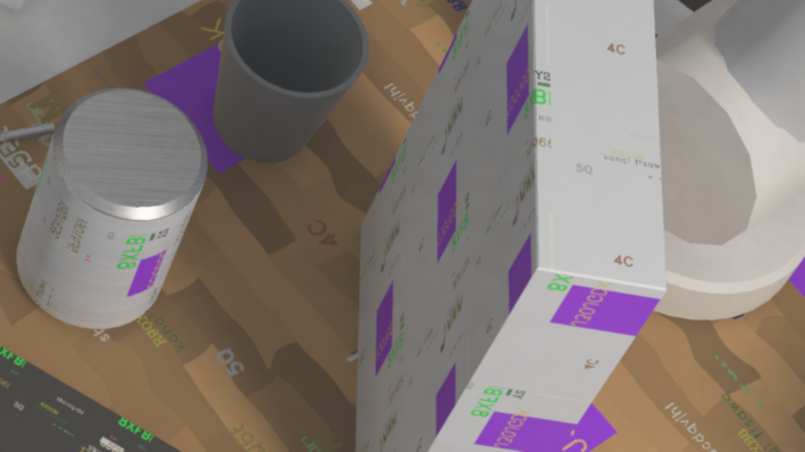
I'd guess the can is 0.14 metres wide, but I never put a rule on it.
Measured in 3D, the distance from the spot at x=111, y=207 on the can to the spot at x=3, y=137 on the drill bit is 0.15 metres.
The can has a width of 0.07 metres.
